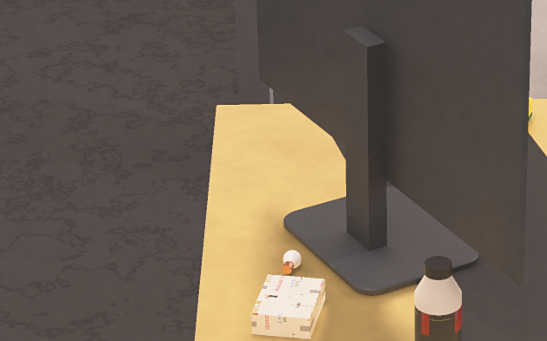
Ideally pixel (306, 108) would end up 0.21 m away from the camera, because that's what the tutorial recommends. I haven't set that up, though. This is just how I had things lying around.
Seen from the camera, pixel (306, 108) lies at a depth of 2.63 m.
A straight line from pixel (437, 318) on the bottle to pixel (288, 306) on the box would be 0.2 m long.
